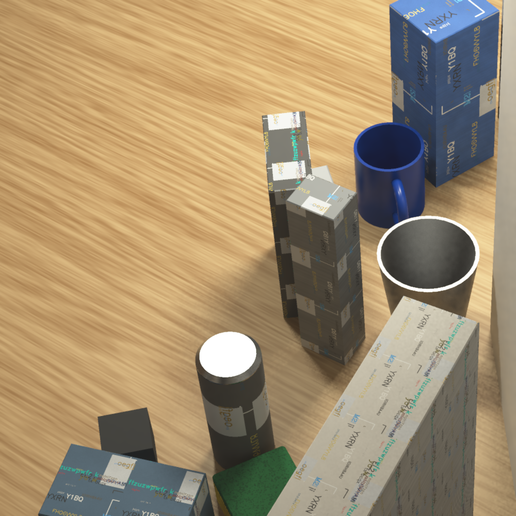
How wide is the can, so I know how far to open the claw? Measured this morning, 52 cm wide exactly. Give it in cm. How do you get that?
52 cm can't be right, so I'll go by the picture.
Distance from the camera ≈ 119.8 cm
Opposite edges: (203, 404), (266, 392)
Span in the image = √((266 − 203)² + (404 − 392)²) = 64 px
Focal length ≈ 1490 px
Physical span = distance from the camera × span in the image / focal length = 119.8 × 64 / 1490 = 5.1 cm
